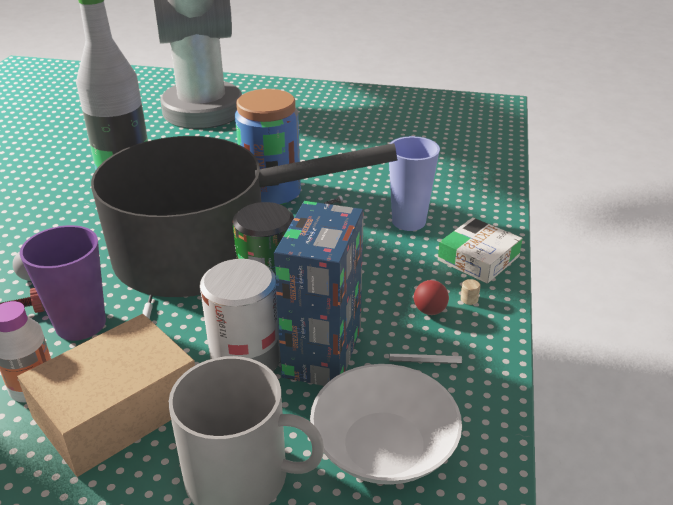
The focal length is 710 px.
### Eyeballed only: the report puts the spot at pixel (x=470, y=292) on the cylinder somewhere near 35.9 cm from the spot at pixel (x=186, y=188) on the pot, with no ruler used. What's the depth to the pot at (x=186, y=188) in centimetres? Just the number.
98.1

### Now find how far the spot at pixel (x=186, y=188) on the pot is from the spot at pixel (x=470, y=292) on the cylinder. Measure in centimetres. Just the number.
41.6

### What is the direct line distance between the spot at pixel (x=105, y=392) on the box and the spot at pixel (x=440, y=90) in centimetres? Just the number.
92.8

